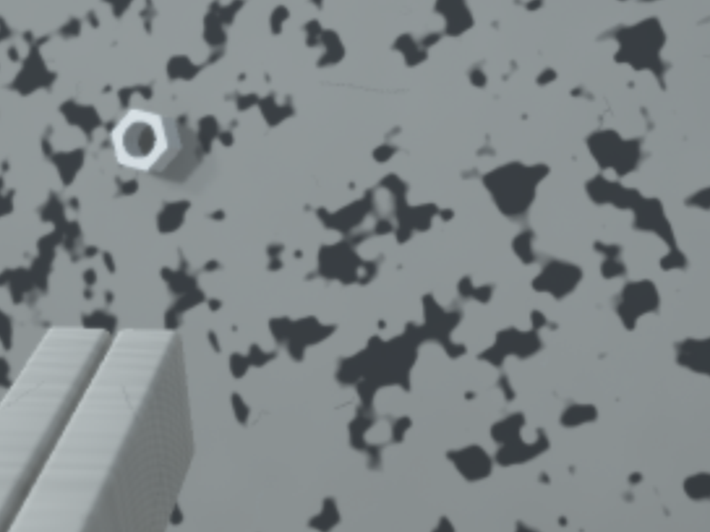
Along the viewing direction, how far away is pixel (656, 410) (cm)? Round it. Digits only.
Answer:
21
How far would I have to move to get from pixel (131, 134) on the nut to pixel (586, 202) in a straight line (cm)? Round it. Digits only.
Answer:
11
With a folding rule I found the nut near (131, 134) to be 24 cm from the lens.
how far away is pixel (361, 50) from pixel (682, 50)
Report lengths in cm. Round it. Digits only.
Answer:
7
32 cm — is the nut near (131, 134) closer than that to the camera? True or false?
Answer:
True
